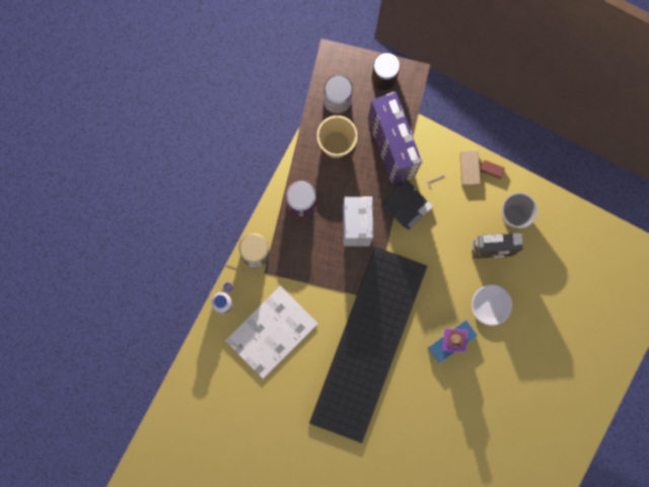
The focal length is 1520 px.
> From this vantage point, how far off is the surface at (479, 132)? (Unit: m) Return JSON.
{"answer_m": 4.46}
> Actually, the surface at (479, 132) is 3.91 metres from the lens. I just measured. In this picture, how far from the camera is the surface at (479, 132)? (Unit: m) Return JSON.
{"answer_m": 3.91}
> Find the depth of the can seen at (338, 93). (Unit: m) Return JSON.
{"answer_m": 3.01}
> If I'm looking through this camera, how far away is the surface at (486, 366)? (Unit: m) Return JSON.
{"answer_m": 3.06}
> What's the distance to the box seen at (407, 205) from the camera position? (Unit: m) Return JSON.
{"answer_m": 3.07}
